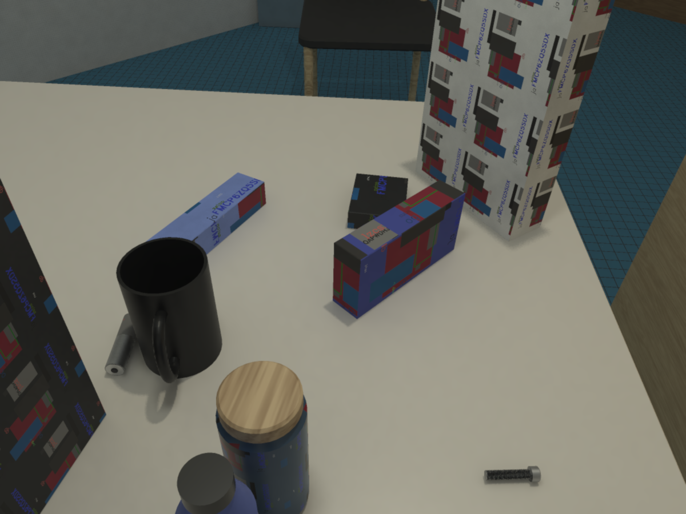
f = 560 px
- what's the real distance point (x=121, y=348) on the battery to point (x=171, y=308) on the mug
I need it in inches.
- A string stretched from point (x=121, y=348) on the battery to point (x=171, y=308) on the mug would measure 4 in.
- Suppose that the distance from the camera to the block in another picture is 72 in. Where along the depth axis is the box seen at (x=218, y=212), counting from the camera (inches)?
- The range from the camera to the box seen at (x=218, y=212) is 26.2 in.
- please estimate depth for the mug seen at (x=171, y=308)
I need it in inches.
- Seen from the camera, the mug seen at (x=171, y=308) lies at a depth of 18.4 in.
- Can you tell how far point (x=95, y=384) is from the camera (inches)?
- Relative to the camera, point (x=95, y=384) sits at a depth of 20.5 in.
